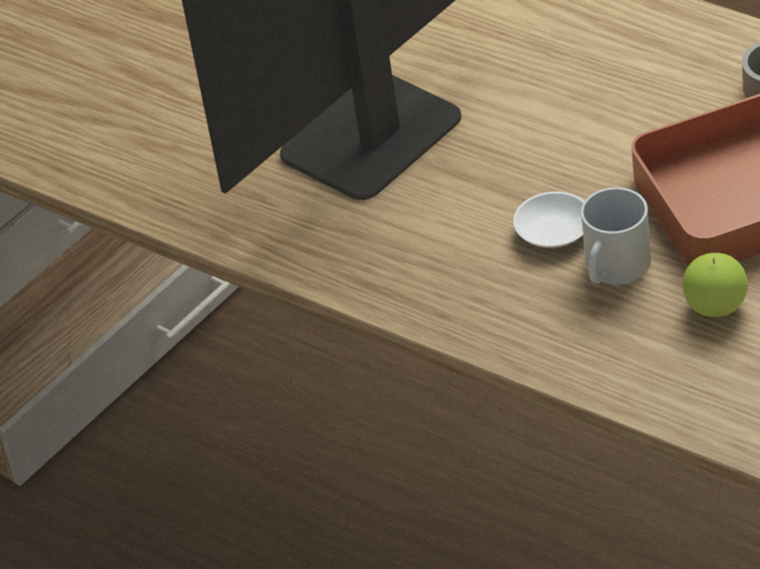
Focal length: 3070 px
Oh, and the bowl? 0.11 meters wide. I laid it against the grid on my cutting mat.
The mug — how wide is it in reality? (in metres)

0.1

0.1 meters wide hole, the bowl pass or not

no

